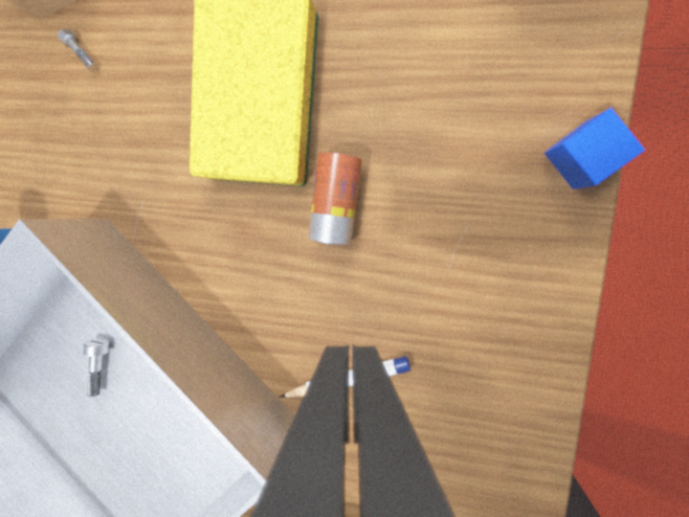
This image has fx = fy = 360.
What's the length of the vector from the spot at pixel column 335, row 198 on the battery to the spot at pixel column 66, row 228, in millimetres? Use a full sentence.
Measured point to point, the spot at pixel column 335, row 198 on the battery and the spot at pixel column 66, row 228 are 165 mm apart.
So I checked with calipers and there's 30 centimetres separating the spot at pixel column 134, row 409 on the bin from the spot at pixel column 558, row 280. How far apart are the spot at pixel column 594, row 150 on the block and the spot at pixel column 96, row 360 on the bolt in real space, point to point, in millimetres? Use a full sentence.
The Euclidean distance from the spot at pixel column 594, row 150 on the block to the spot at pixel column 96, row 360 on the bolt measures 330 mm.
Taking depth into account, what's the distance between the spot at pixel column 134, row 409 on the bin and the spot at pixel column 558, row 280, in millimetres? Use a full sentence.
From the spot at pixel column 134, row 409 on the bin to the spot at pixel column 558, row 280 it is 300 mm.
